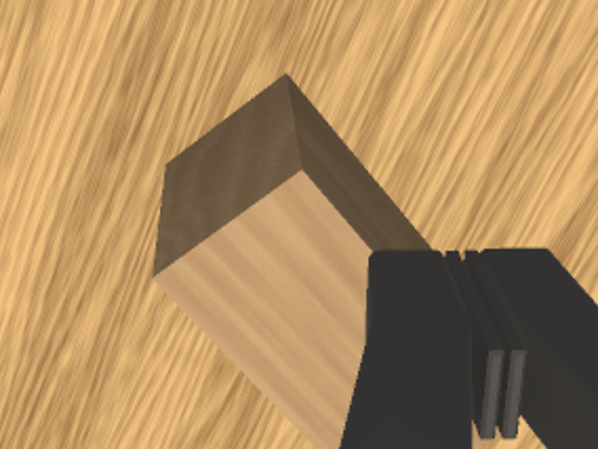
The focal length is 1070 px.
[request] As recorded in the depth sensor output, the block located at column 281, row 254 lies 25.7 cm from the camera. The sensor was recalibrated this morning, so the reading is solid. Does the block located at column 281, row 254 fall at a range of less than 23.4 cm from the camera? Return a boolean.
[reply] False
